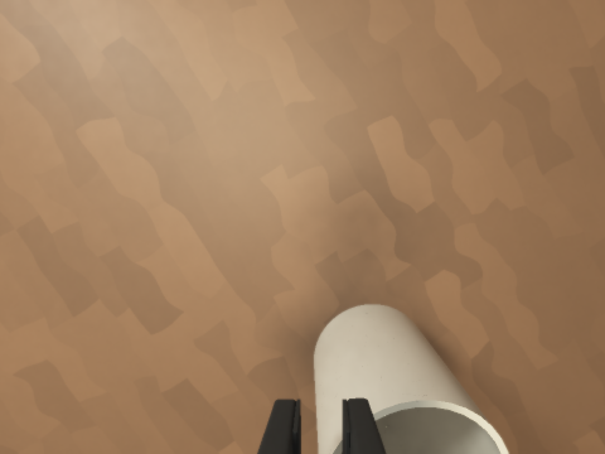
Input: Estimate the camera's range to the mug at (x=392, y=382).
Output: approximately 15.5cm
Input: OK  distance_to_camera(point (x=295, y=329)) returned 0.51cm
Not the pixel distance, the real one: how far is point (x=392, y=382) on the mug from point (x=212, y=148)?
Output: approximately 17.5cm
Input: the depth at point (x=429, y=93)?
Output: approximately 23cm
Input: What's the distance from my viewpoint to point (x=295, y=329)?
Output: 0.51cm can't be right. It looks like about 25.3cm.
